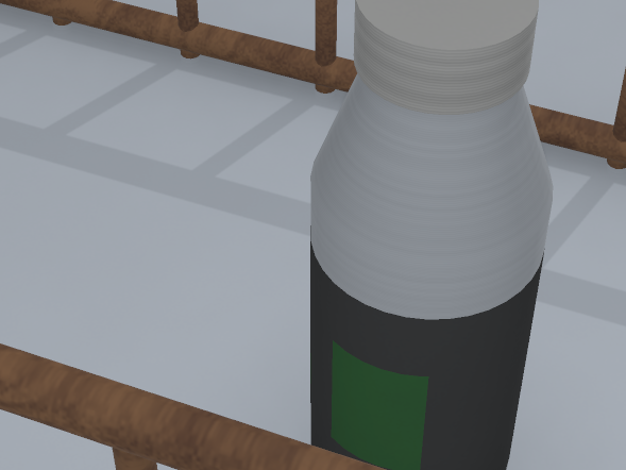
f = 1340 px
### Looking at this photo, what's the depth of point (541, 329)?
345 mm.

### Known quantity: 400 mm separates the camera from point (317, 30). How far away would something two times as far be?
800 mm.

